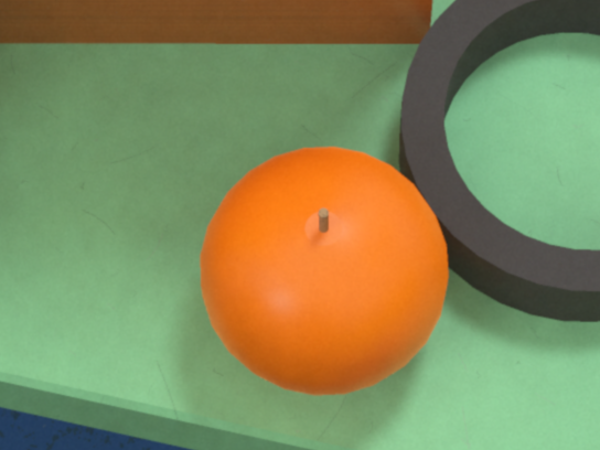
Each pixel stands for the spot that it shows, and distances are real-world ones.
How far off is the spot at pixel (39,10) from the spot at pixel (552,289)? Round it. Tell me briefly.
It's about 16 centimetres.
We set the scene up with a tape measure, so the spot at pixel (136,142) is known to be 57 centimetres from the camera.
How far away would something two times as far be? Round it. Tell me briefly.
It works out to 114 centimetres.
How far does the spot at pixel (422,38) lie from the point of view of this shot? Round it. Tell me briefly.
It's 58 centimetres away.
